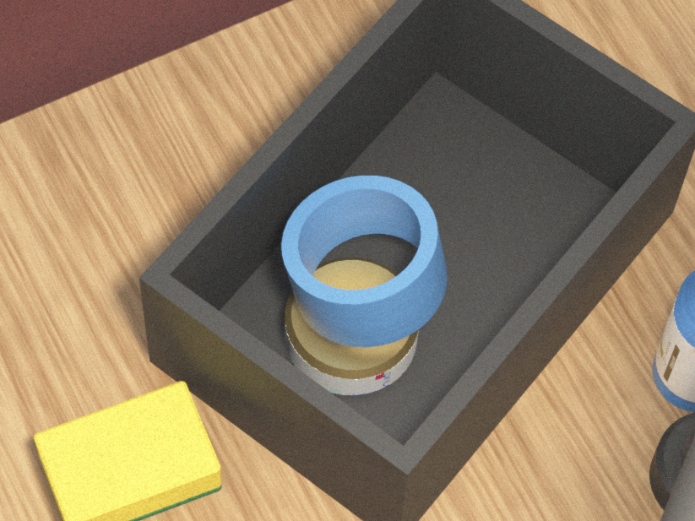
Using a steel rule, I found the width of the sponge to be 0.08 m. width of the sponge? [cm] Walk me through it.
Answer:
Real span ≈ 8.0 cm (your figure)
There's nothing to calculate: the width is 8.0 cm.
